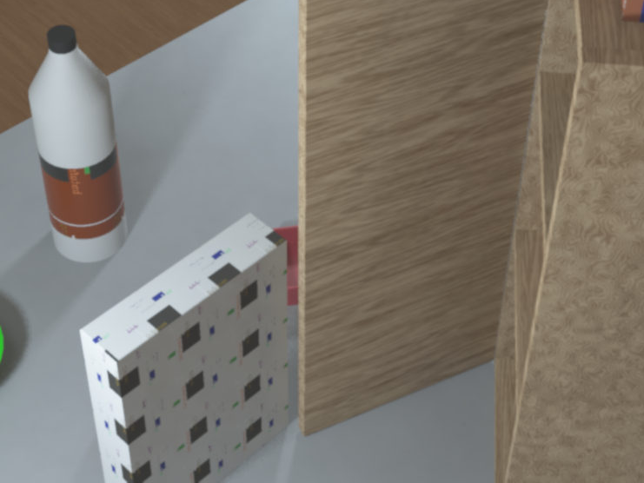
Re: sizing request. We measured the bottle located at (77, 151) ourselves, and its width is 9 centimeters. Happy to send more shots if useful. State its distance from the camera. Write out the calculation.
Actual span ≈ 9.0 cm (from the question)
Edge pixels: (38, 149), (115, 136)
Apparent span = √((115 − 38)² + (149 − 136)²) = 78 px
Focal length ≈ 1430 px
Depth = focal length × actual span / apparent span = 1430 × 9.0 / 78 = 165.0 cm
